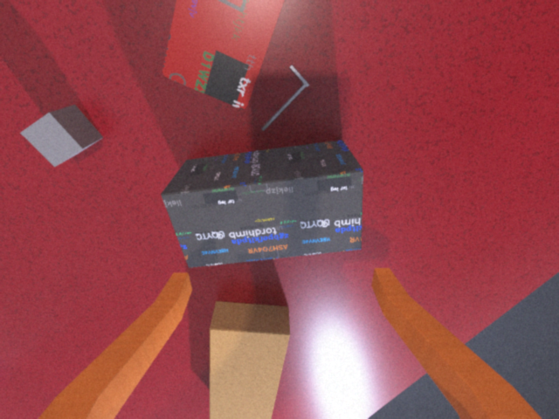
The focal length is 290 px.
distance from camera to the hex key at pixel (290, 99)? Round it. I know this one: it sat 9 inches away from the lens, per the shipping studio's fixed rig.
9 inches

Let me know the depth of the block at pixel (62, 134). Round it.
approx. 8 inches

